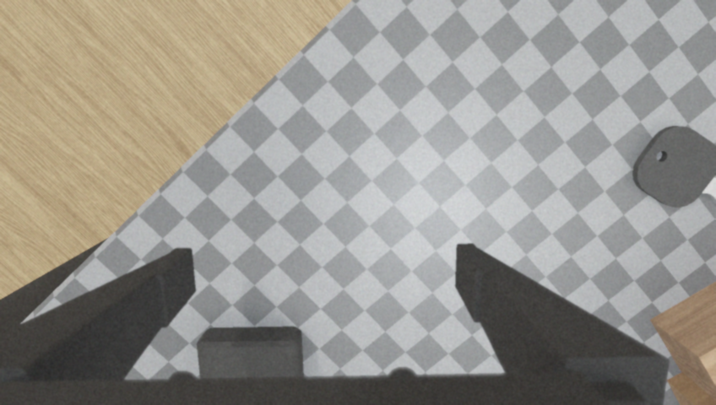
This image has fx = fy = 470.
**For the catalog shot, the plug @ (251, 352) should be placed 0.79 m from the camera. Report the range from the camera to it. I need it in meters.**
0.177 metres

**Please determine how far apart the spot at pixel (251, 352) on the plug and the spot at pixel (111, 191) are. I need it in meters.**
0.903 metres

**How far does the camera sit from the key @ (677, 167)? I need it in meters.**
0.174 metres

